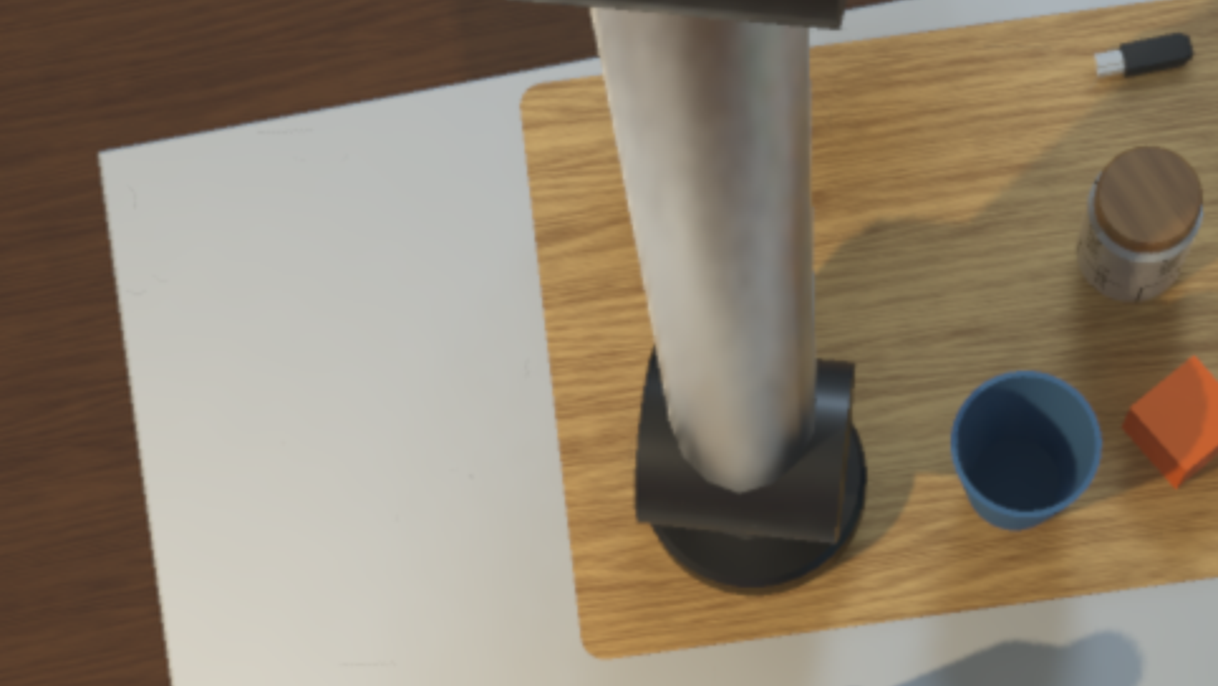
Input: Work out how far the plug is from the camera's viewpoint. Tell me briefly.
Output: Maybe 4.5 ft.
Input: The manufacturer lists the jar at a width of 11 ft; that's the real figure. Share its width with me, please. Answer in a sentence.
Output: It looks closer to 0.2 ft, so I'd double-check that 11 ft.
